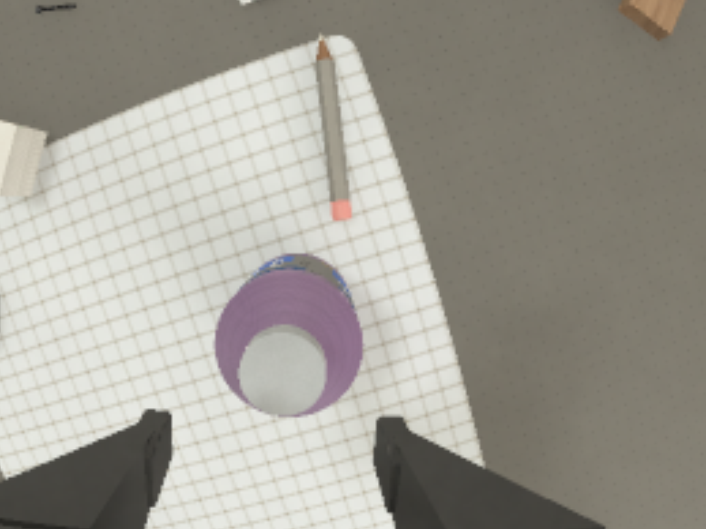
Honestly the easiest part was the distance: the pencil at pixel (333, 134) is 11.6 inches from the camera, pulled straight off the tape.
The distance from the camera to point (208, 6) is 11.6 inches.
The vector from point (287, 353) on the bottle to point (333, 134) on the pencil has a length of 5.5 inches.
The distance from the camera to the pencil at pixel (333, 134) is 11.6 inches.
